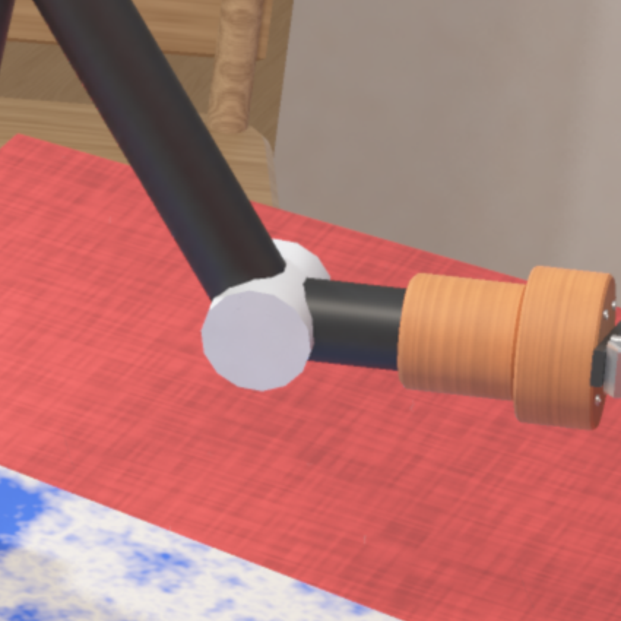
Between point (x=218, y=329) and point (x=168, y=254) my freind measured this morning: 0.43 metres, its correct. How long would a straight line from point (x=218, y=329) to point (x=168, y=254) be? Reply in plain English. That's given as 0.43 metres.
